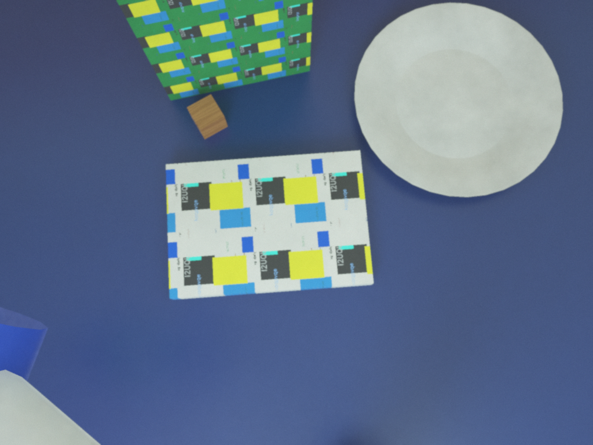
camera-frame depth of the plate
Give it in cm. About 73.2 centimetres
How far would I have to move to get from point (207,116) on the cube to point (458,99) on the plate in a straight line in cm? About 32.8 centimetres
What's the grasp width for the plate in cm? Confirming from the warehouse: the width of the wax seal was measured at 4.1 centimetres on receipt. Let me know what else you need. About 26.5 centimetres
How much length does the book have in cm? About 24.4 centimetres
